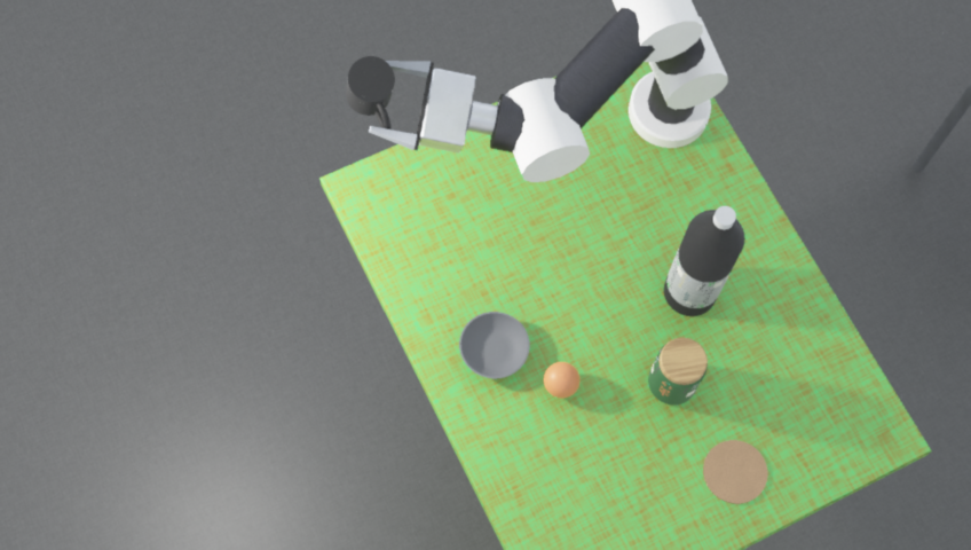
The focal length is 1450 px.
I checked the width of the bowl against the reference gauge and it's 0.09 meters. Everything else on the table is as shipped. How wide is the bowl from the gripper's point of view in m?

0.09 meters

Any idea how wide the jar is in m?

0.06 meters

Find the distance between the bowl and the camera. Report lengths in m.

1.91 meters

